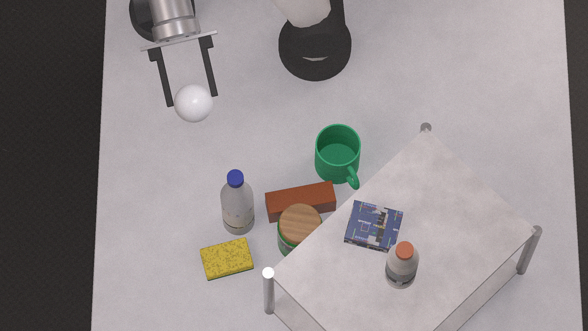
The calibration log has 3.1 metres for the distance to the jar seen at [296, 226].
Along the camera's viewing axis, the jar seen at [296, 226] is 3.1 metres out.
